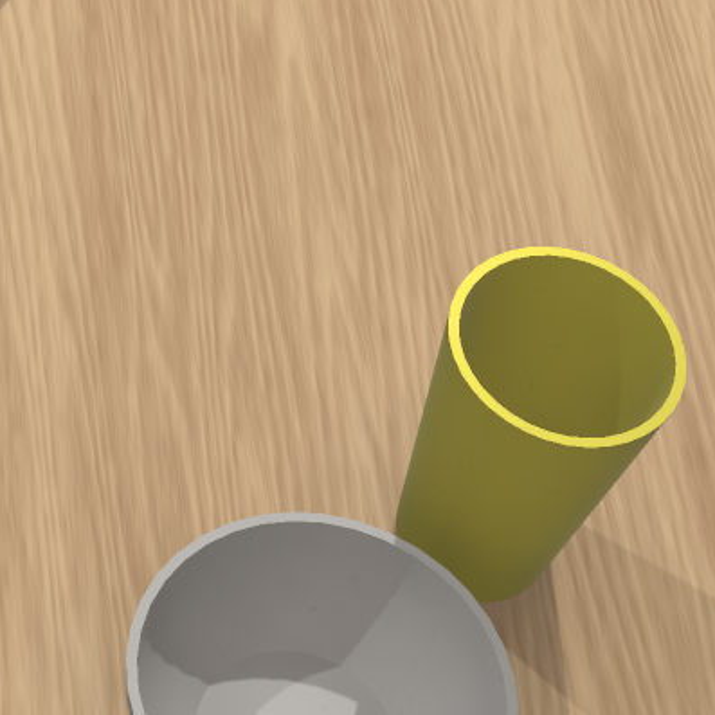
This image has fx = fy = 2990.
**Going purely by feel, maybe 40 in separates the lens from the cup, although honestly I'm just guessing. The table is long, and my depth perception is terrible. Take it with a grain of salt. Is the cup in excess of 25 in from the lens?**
yes

